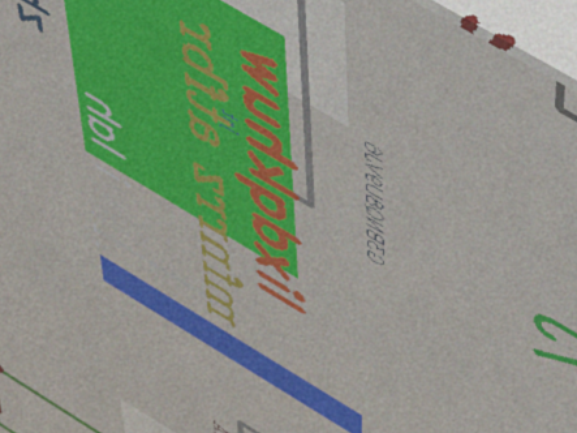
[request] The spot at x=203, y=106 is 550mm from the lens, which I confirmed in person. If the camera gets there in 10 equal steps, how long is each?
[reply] 55mm
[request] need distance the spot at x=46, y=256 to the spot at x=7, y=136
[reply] 34mm
